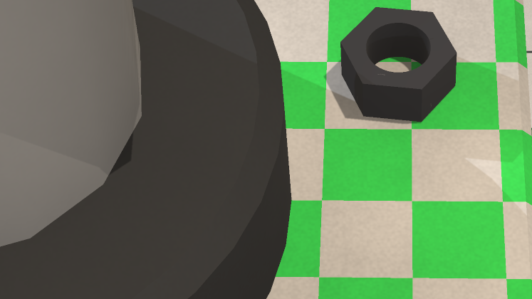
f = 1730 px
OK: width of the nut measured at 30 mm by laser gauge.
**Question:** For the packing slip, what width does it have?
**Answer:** 30 mm.

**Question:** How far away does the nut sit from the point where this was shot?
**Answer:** Around 462 mm.

